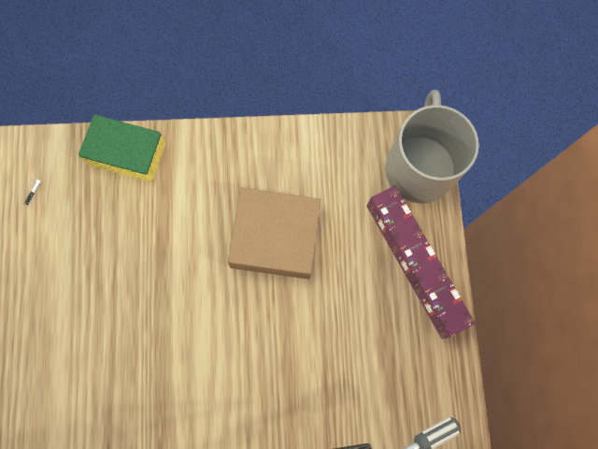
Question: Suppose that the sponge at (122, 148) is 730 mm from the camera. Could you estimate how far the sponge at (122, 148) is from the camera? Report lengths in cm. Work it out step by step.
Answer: Depth ~ 73.0 cm (as stated)
No estimate is needed, so the answer is 73.0 cm.
